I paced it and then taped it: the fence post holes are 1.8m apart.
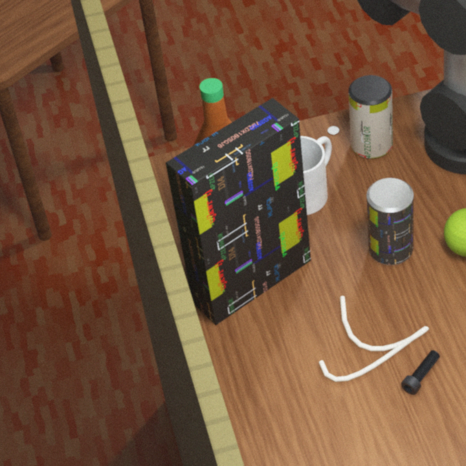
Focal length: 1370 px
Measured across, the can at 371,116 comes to 0.06m.
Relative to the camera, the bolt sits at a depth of 1.84m.
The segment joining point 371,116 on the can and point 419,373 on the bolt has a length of 0.43m.
